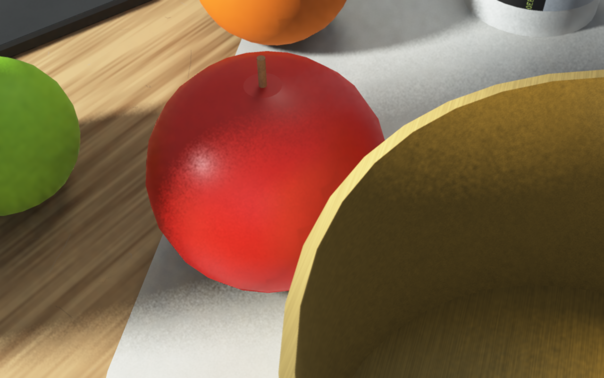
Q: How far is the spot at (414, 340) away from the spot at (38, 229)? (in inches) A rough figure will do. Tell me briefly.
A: About 6 inches apart.
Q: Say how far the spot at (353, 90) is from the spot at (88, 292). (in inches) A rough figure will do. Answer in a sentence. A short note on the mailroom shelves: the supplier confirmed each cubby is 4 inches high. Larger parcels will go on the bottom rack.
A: I'd say 5 inches.
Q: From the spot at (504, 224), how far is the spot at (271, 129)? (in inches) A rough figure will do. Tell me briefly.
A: roughly 3 inches
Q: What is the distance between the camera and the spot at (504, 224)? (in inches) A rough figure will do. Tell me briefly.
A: Somewhere near 9 inches.
